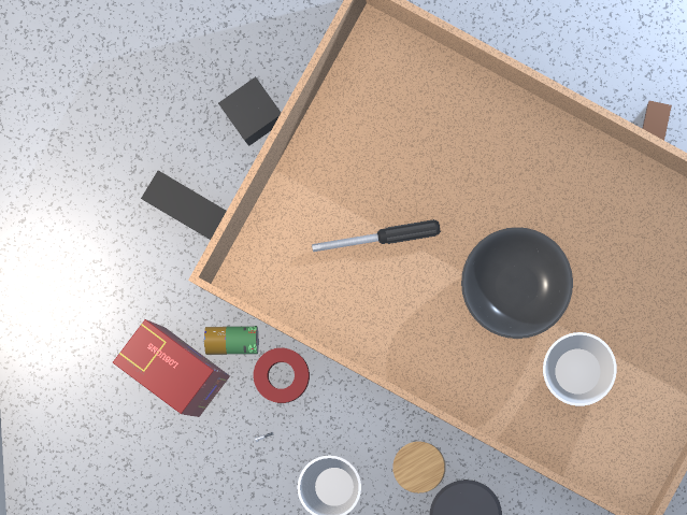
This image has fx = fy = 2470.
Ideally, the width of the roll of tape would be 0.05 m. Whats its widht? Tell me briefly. 0.06 m or so.
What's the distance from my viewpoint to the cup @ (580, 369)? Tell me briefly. Close to 2.92 m.
